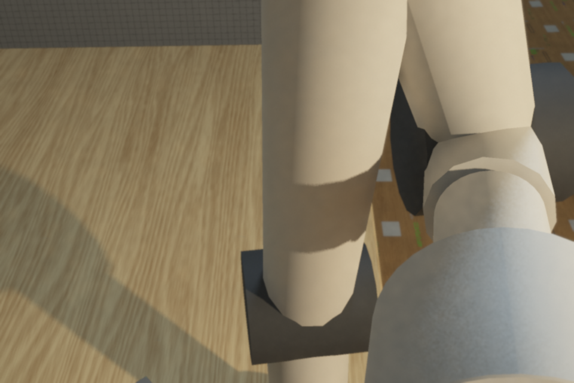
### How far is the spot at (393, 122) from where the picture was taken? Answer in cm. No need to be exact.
38 cm

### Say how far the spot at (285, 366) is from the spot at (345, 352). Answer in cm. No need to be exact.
4 cm

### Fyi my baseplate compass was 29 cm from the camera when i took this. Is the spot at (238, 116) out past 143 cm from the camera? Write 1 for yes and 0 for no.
0

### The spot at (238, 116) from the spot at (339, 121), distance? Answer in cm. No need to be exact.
67 cm

